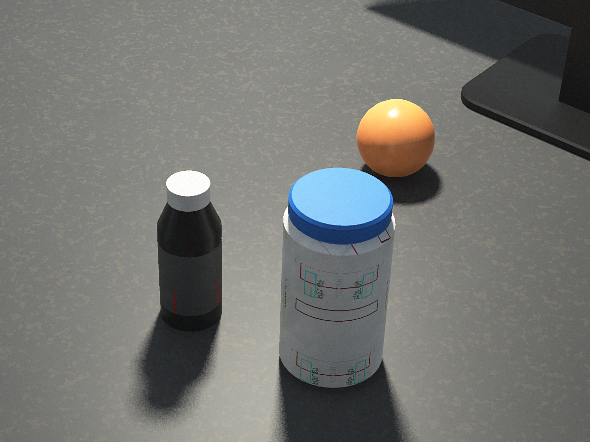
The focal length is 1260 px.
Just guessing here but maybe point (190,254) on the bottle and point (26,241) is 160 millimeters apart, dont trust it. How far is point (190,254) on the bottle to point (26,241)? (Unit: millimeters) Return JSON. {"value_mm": 183}
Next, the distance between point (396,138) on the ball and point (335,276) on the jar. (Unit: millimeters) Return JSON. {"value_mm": 256}
